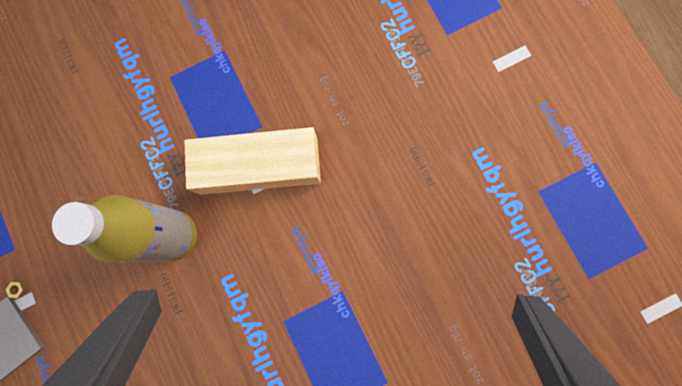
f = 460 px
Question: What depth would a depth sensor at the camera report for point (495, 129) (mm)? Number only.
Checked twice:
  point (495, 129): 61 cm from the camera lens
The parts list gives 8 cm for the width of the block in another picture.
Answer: 610

